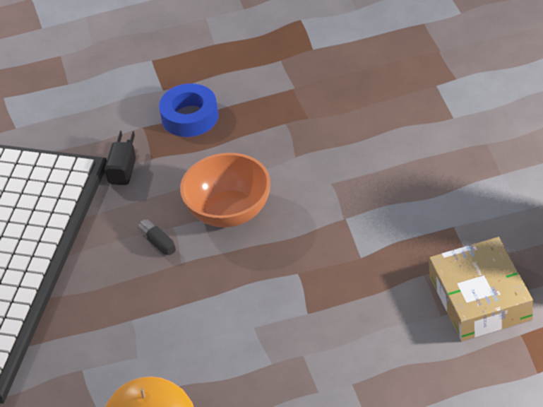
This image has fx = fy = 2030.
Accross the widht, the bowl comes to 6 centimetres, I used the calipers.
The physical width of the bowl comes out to 6 centimetres.
